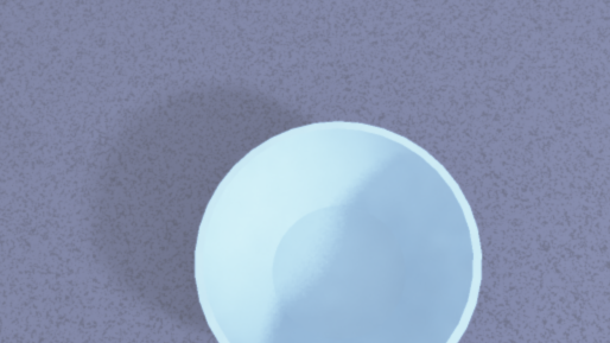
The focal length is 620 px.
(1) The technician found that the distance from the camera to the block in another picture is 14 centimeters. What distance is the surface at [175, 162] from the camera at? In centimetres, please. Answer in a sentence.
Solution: The camera is 29 centimeters from the surface at [175, 162].
